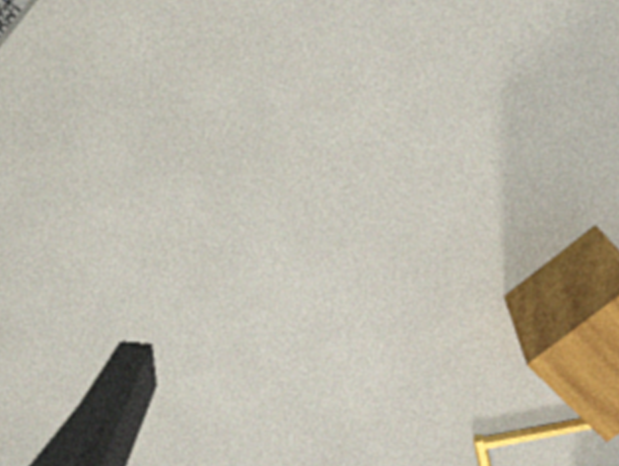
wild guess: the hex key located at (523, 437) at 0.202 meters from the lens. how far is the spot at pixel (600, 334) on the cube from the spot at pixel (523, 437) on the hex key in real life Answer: 0.068 meters.
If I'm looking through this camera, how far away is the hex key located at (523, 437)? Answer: 0.269 meters.
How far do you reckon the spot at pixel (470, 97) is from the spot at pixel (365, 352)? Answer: 0.088 meters.
